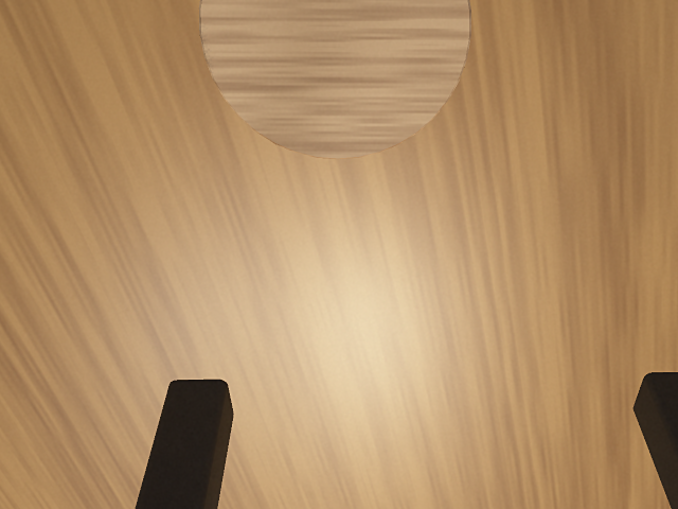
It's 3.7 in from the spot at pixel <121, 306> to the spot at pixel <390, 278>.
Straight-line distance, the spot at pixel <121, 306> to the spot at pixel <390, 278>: 3.7 in.
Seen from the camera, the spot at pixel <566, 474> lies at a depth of 11.4 in.
